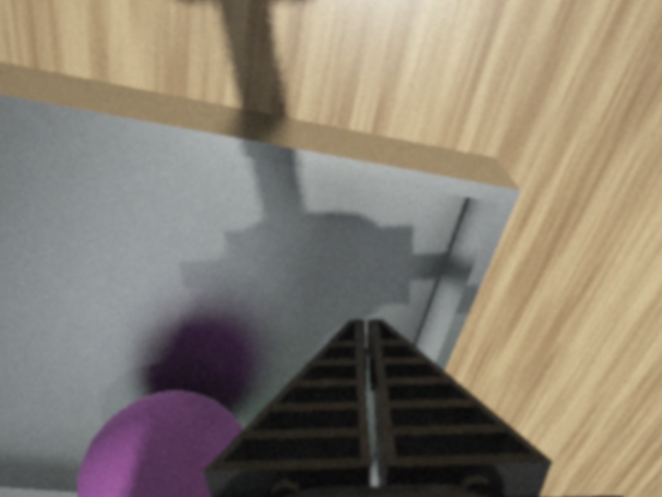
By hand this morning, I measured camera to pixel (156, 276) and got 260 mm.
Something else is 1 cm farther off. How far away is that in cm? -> 27 cm
